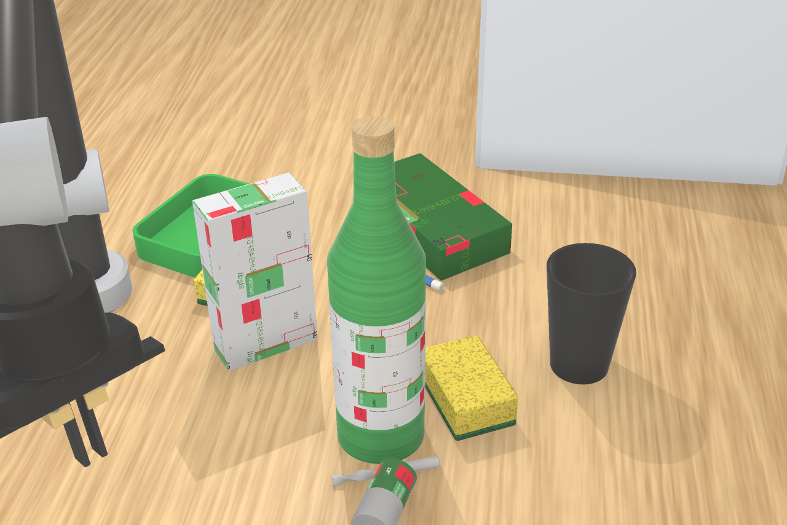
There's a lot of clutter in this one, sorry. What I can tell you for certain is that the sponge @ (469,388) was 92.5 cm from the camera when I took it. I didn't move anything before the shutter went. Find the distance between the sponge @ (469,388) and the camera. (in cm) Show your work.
Depth ≈ 92.5 cm (from the question)
So the depth is 92.5 cm.
